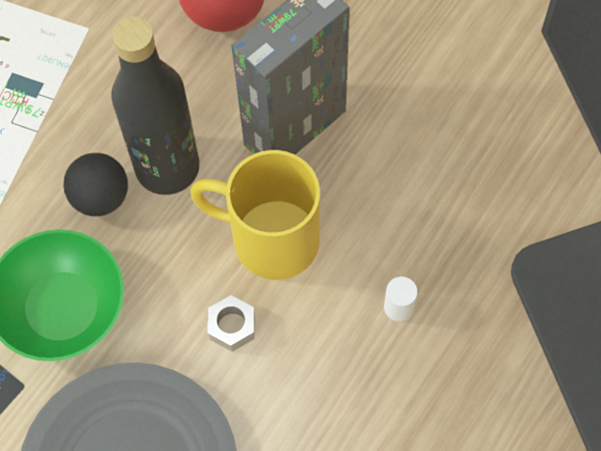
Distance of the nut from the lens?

43.4 inches

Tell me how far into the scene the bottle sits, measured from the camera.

40.2 inches

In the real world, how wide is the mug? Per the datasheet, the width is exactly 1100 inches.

1100 inches can't be right. It looks like about 3.4 inches.

